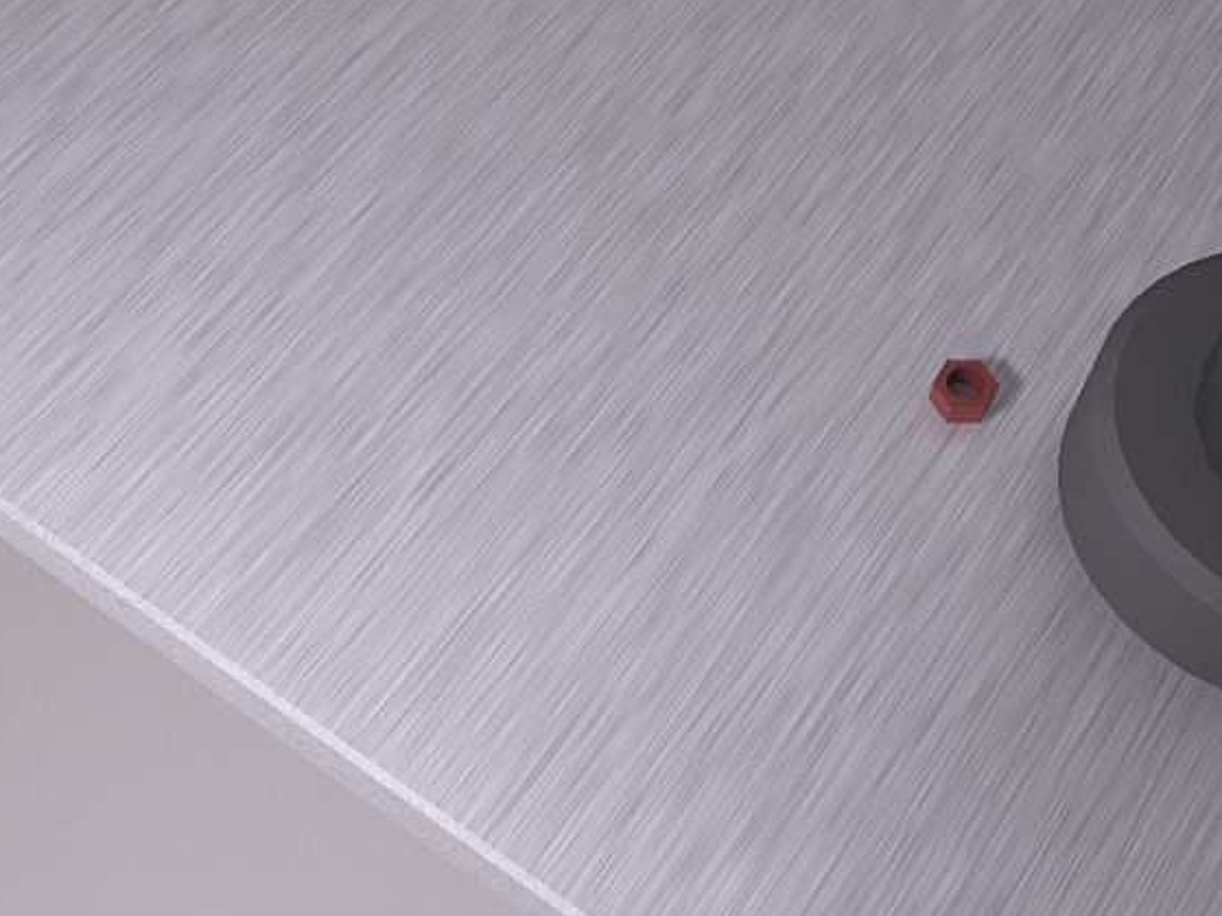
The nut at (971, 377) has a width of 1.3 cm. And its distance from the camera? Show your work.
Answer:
True span = 1.3 cm (from the question)
Opposite edges: (936, 376), (988, 405)
Span in the image = √((988 - 936)² + (405 - 376)²) = 60 px
Focal length ≈ 1750 px
Distance from the camera = focal length · true span / span in the image = 1750 · 1.3 / 60 = 37.9 cm
